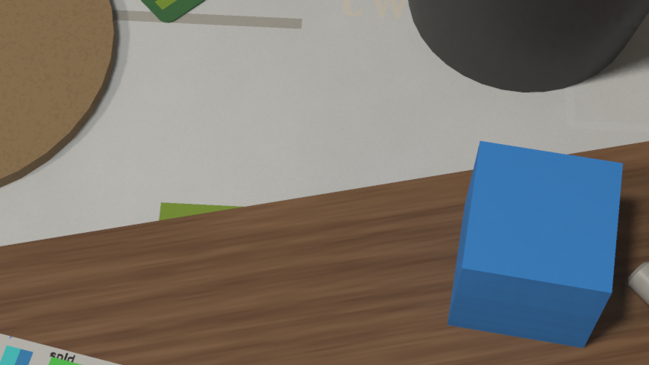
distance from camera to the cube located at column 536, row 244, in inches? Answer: Its depth is about 11.7 inches.
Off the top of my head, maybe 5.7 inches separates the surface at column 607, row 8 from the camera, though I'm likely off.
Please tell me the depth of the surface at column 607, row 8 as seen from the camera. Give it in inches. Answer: Around 12.3 inches.
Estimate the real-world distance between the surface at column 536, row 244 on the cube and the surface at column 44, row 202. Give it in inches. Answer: Around 4.9 inches.
